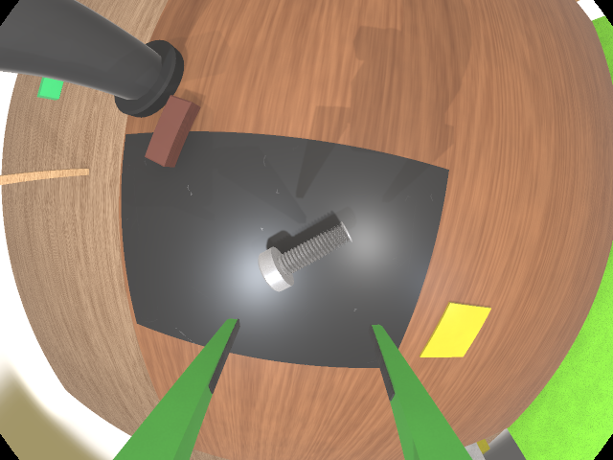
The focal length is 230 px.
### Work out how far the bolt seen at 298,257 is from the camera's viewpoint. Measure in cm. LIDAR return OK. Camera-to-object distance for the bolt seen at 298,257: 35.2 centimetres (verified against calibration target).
35.2 centimetres.

